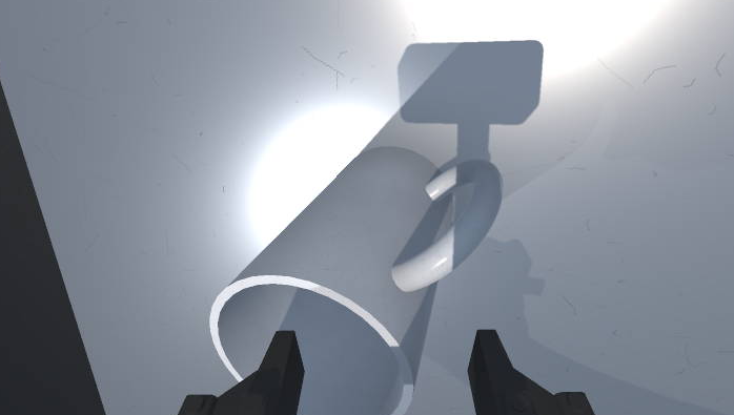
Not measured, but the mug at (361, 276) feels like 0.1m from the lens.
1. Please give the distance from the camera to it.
around 0.105m
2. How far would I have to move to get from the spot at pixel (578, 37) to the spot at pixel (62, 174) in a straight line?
around 0.356m
